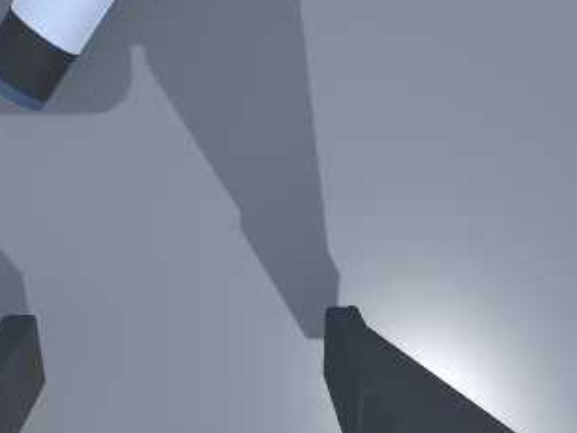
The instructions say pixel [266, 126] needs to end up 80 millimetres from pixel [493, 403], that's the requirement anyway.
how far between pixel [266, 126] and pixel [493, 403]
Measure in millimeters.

~94 millimetres

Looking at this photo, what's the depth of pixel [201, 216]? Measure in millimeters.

~130 millimetres

